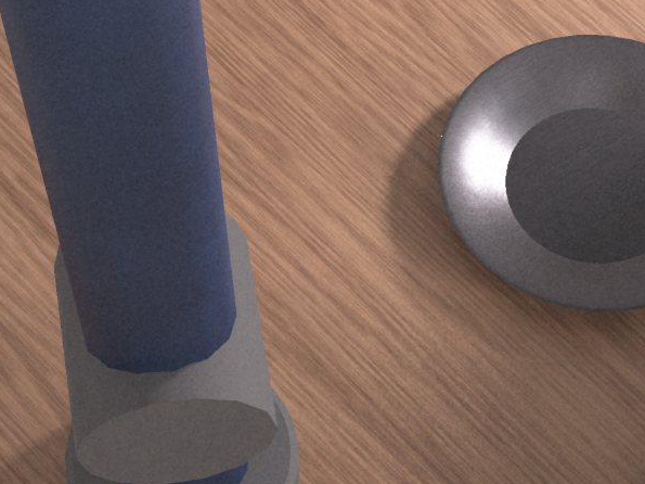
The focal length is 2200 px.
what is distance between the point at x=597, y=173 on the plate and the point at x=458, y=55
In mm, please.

112mm.

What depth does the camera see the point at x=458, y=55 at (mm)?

1289mm.

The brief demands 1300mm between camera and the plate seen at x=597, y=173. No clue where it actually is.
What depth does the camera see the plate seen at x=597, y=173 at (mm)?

1245mm.

